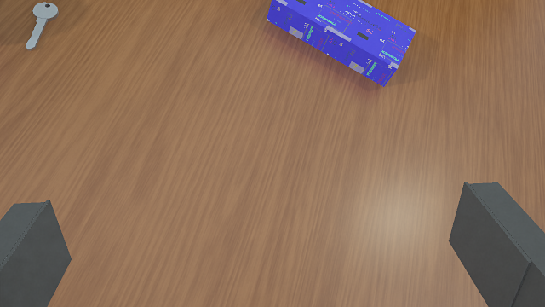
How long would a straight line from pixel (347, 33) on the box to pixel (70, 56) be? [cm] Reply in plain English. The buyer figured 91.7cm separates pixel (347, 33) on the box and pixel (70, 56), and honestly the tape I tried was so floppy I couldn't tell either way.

Straight line: 23.3 centimeters.

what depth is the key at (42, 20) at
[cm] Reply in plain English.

Estimated at 33 centimeters.

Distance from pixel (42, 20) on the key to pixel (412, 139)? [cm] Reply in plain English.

I get 32.5 centimeters.

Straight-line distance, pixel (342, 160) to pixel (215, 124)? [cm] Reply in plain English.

It's about 10.6 centimeters.

